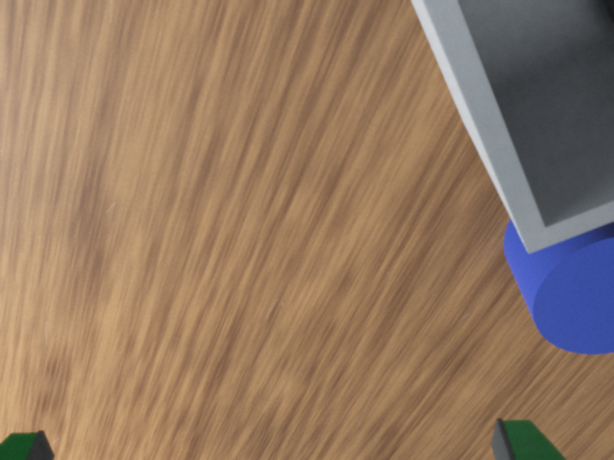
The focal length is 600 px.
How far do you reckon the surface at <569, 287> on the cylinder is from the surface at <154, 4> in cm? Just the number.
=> 16.2
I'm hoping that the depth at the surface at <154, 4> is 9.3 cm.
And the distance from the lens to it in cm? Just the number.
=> 18.8
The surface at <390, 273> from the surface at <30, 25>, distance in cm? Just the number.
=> 15.8
